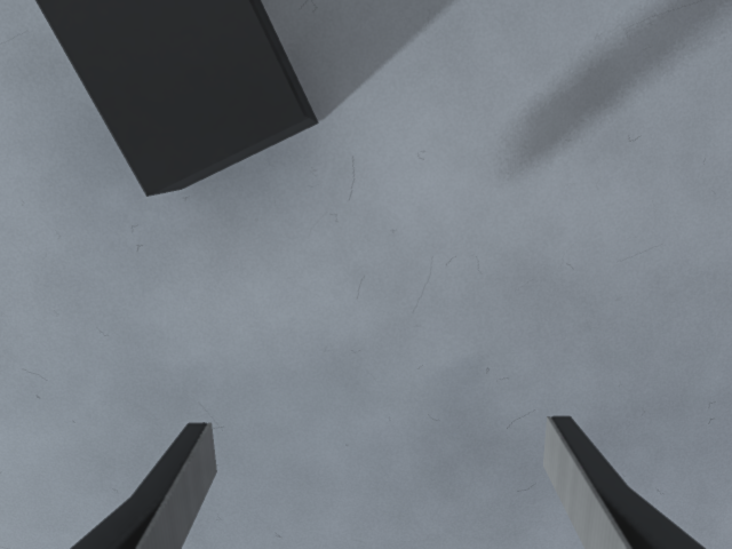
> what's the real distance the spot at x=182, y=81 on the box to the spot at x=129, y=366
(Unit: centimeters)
roughly 9.3 cm
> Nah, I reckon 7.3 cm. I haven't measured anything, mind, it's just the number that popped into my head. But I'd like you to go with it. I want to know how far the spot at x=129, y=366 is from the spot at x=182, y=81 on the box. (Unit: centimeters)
roughly 9.3 cm
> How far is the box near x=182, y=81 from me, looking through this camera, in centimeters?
roughly 12.4 cm
